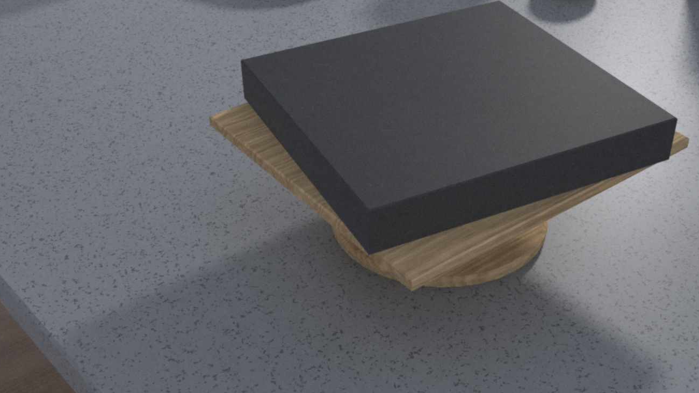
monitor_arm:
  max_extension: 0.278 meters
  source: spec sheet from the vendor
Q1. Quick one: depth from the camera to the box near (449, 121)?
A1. 0.517 meters

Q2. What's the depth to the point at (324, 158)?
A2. 0.49 meters

